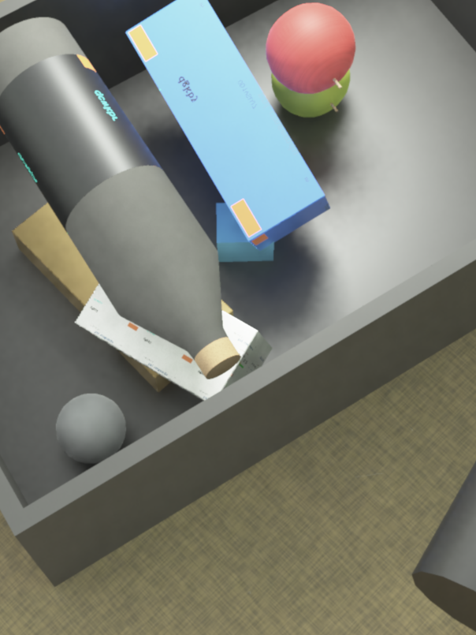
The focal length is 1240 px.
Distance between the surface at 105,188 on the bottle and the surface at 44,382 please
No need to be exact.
0.22 metres

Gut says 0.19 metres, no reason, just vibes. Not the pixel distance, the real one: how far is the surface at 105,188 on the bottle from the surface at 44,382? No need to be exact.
0.22 metres

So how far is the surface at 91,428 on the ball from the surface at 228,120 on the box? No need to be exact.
0.27 metres

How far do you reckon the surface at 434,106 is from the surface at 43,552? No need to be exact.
0.56 metres

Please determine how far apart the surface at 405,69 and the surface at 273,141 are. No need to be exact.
0.23 metres

